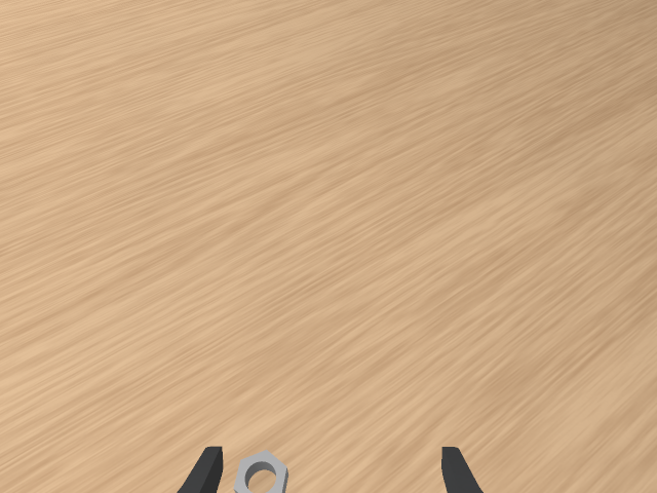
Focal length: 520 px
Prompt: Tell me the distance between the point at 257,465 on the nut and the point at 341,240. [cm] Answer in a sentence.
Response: Going straight from the point at 257,465 on the nut to the point at 341,240 covers 9 cm.

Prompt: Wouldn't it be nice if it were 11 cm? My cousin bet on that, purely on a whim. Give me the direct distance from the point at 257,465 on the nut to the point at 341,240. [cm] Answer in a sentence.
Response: Taking depth into account, the point at 257,465 on the nut and the point at 341,240 are 9 cm apart.

